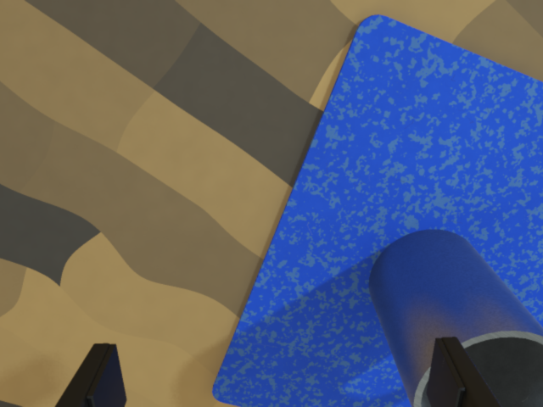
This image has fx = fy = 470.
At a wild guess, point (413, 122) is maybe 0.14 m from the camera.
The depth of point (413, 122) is 0.227 m.
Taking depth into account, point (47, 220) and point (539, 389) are 0.249 m apart.
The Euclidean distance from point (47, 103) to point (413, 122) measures 0.175 m.
